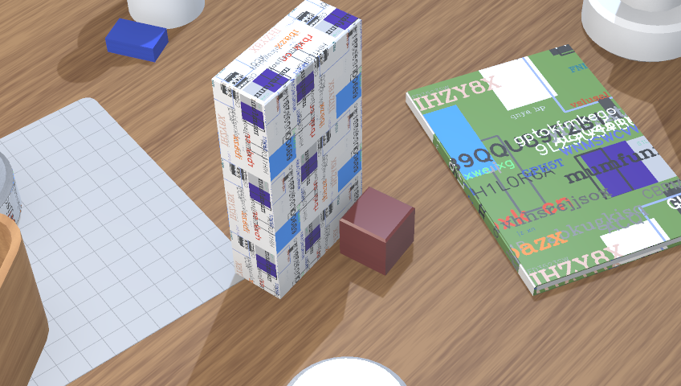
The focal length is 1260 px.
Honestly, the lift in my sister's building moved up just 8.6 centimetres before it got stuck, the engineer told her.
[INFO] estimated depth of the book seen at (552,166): 85.7 centimetres
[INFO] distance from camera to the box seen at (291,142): 71.5 centimetres
